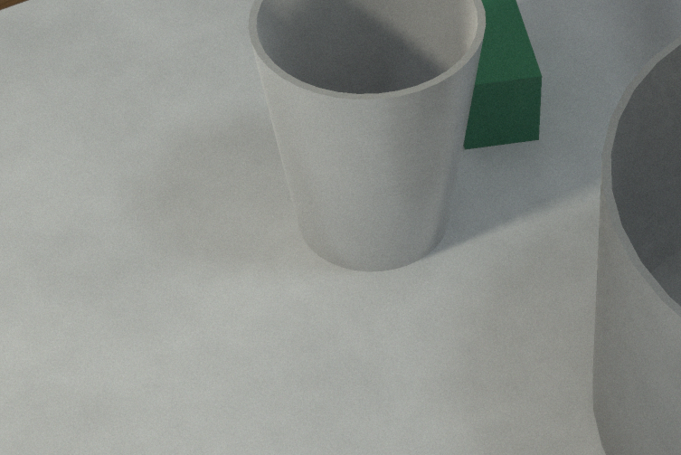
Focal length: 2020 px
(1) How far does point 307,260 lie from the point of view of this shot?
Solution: 807 millimetres
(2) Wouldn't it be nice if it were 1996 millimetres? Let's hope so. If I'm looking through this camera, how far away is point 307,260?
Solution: 807 millimetres
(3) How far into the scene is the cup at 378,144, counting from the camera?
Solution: 738 millimetres
